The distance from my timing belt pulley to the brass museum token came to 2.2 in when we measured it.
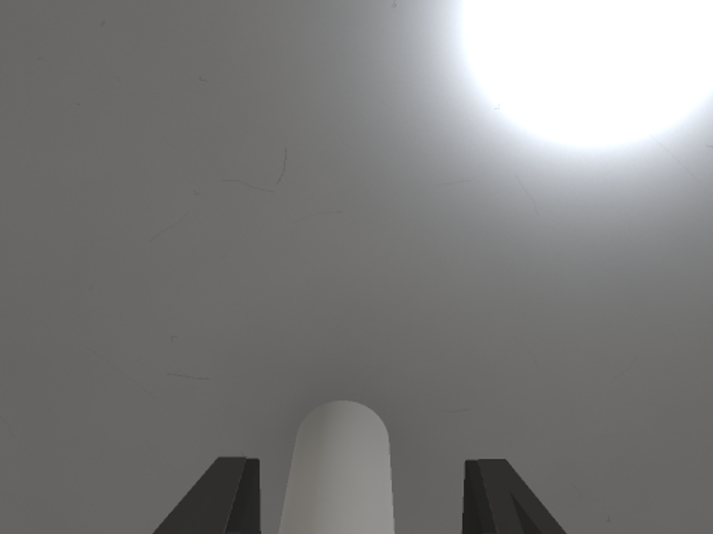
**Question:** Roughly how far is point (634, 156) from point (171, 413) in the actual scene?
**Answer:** 5.7 in

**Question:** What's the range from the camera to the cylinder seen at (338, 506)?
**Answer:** 6.9 in

